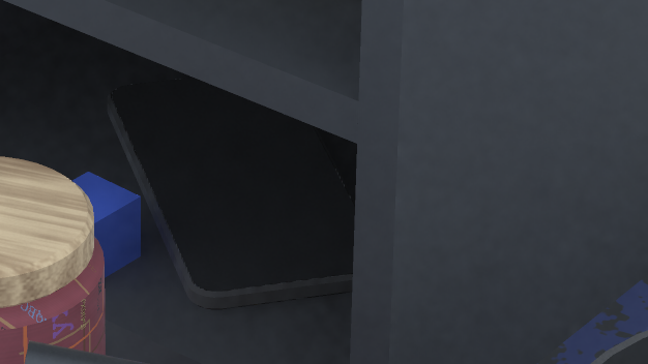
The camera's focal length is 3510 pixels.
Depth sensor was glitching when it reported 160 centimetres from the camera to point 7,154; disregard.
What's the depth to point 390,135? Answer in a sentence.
The scene depth at point 390,135 is 116.5 centimetres.

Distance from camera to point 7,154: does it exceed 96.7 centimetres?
yes

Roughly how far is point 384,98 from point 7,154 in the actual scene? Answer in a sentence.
Between point 384,98 and point 7,154, the distance is 27.5 centimetres.

